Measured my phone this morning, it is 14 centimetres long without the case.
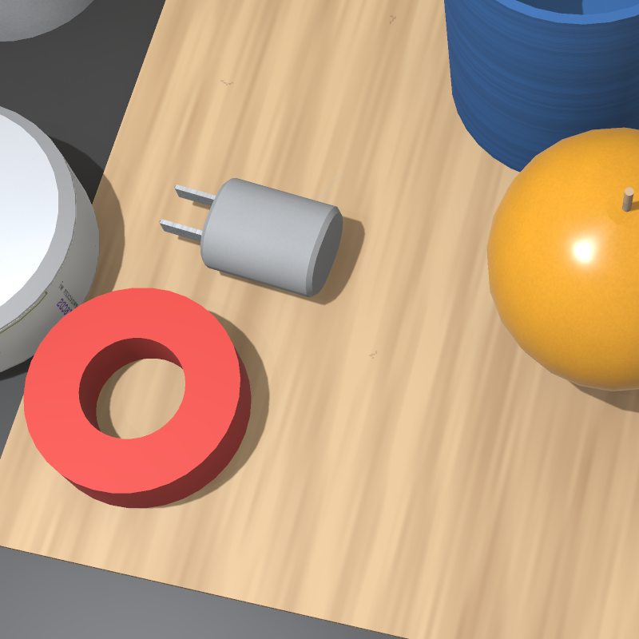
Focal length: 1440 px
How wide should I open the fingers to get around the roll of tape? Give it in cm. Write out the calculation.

Distance ≈ 44.0 cm
Edges: (61, 319), (217, 475)
Size in the image = √((217 − 61)² + (475 − 319)²) = 221 px
True size = distance × size in the image ÷ focal length = 44.0 × 221 ÷ 1440 = 6.8 cm
